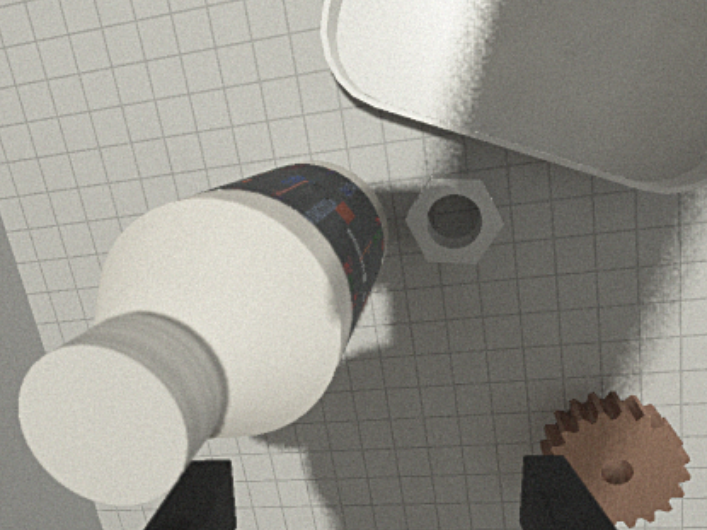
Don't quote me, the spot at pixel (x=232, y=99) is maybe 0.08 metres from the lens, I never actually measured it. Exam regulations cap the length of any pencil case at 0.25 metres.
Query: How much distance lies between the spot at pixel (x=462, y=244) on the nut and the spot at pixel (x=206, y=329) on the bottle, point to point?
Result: My estimate is 0.12 metres.
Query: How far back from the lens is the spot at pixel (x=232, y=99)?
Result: It's roughly 0.21 metres from the lens.
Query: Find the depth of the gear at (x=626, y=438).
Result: Approximately 0.2 metres.
